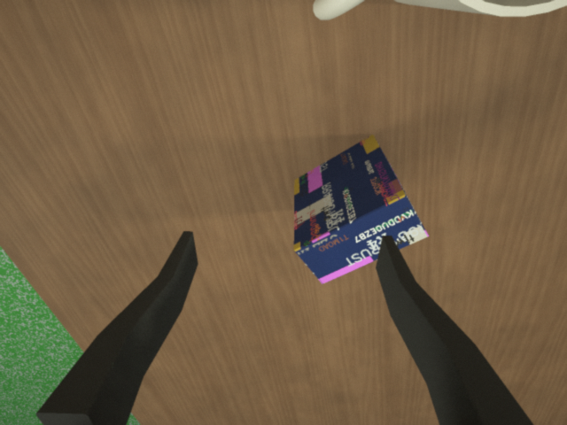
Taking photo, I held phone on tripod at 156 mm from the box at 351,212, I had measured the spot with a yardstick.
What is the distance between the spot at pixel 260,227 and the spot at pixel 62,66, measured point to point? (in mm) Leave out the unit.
150
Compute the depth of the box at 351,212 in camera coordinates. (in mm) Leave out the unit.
156
